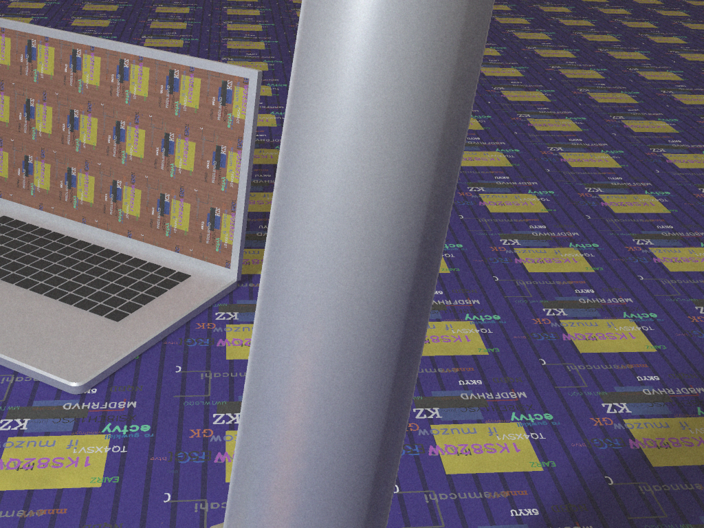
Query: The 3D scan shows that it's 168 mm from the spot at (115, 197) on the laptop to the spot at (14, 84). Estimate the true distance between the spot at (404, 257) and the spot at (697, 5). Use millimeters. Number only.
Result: 2426
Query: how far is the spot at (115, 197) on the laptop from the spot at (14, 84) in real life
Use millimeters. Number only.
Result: 168
